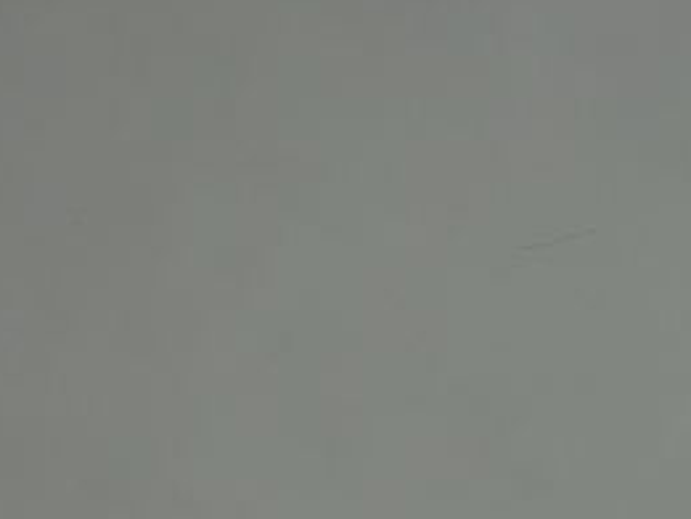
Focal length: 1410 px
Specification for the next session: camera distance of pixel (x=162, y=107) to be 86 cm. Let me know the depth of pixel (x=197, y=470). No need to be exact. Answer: It's roughly 23 cm from the lens.
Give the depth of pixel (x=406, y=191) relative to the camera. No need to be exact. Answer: Estimated at 25 cm.
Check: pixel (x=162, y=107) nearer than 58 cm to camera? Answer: Yes
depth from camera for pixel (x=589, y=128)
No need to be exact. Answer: Depth: 25 cm.
